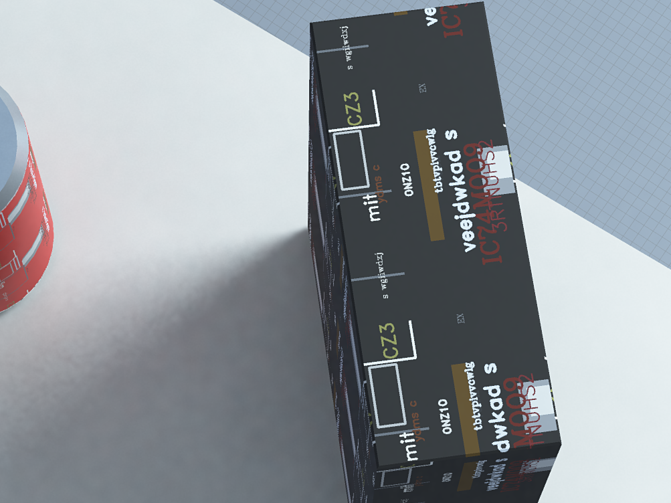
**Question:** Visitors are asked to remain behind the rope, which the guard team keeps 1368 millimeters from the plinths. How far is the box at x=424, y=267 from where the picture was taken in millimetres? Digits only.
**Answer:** 810

